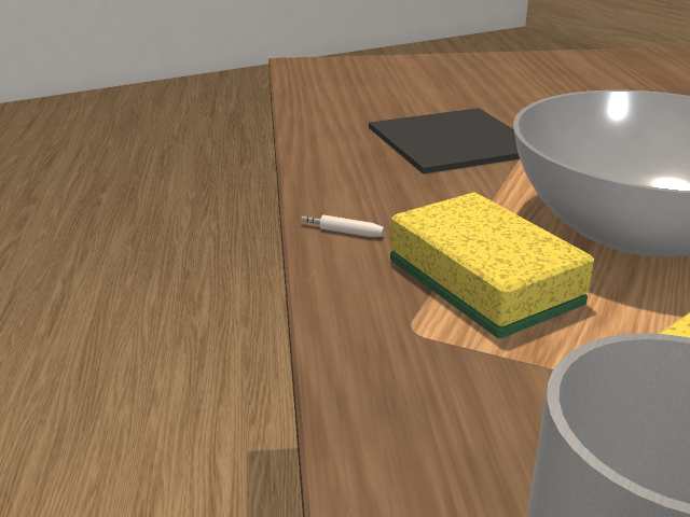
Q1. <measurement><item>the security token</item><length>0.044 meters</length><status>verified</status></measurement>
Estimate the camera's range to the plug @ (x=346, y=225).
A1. About 0.474 meters.

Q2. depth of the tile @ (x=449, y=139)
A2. About 0.604 meters.

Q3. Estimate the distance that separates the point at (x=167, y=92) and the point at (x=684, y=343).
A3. About 3.018 meters.

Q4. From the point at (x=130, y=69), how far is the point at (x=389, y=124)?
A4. About 2.719 meters.

